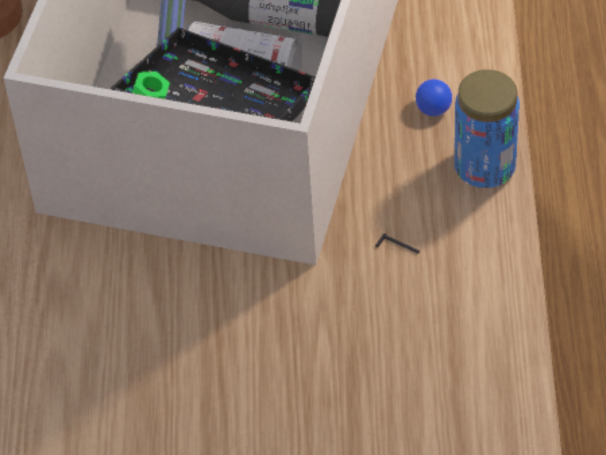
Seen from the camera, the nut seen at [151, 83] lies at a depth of 7.2 ft.
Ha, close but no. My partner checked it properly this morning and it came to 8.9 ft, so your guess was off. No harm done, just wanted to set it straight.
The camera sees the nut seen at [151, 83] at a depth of 8.9 ft.
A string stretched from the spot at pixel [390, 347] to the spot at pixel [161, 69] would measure 1.5 ft.
